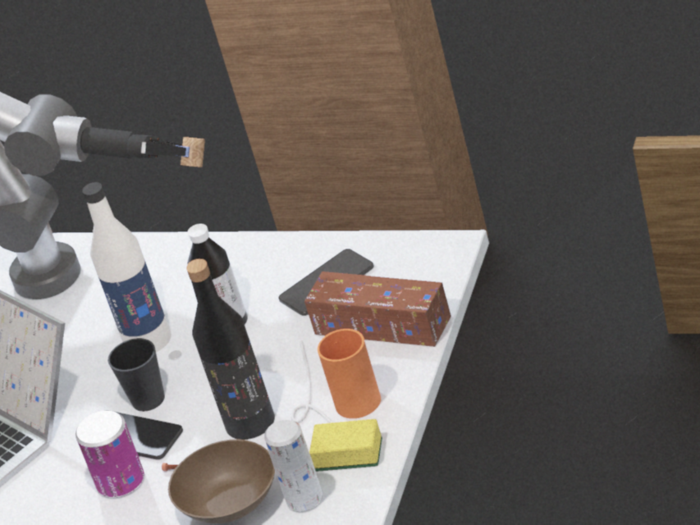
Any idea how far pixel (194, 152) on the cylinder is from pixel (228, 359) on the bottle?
1.3 feet
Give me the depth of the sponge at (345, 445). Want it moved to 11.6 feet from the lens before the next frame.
11.2 feet
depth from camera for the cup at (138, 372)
11.7 feet
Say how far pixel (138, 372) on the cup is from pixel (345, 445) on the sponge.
1.2 feet
